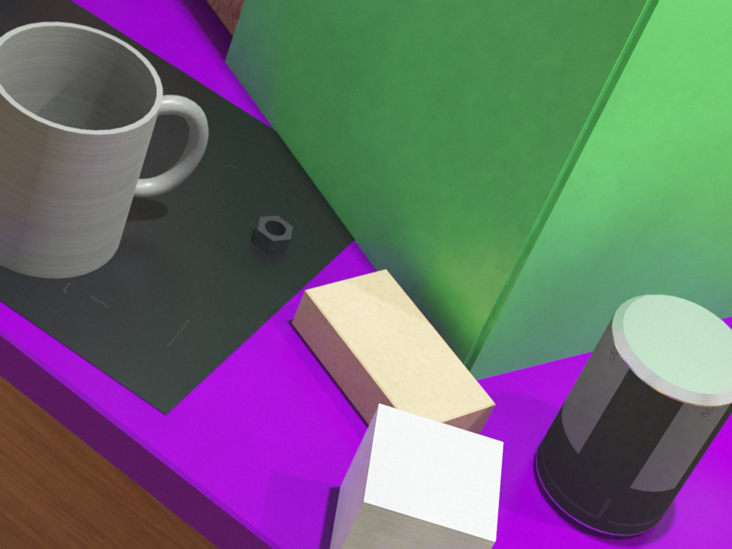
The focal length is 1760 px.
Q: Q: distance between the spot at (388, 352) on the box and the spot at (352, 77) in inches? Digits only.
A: 6.7
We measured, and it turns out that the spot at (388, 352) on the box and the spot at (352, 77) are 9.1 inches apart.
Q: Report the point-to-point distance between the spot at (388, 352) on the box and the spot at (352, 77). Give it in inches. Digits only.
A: 9.1
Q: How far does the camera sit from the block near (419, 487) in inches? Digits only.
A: 42.9
